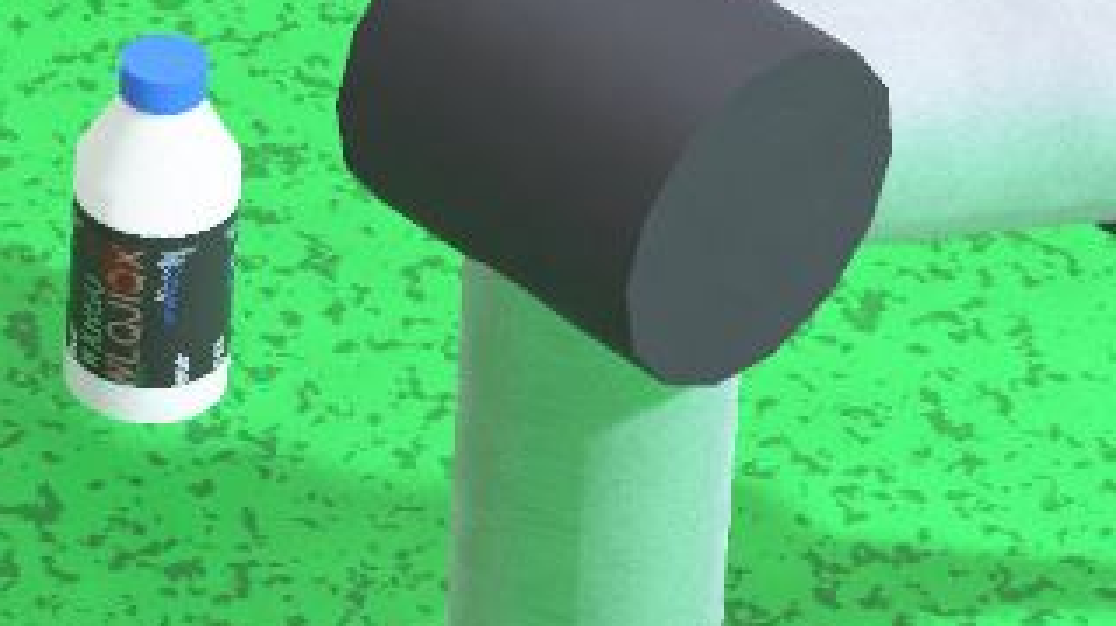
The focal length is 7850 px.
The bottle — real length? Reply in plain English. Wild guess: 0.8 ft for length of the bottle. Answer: The span of the bottle along its longest direction is 0.5 ft.
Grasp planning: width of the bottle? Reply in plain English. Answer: Measured across, the bottle comes to 0.2 ft.
